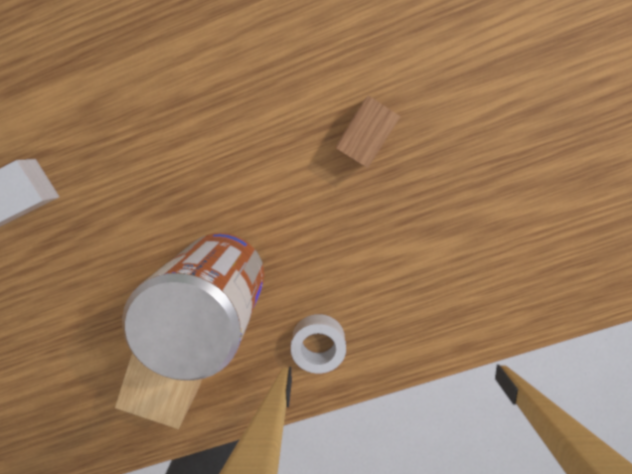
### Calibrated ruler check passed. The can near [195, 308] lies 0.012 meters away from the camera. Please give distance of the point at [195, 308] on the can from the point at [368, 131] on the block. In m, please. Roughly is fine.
0.17 meters

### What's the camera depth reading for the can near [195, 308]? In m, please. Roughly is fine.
About 0.22 meters, going by the photo. Is 0.012 meters a typo?

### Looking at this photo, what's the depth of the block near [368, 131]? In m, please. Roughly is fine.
0.28 meters

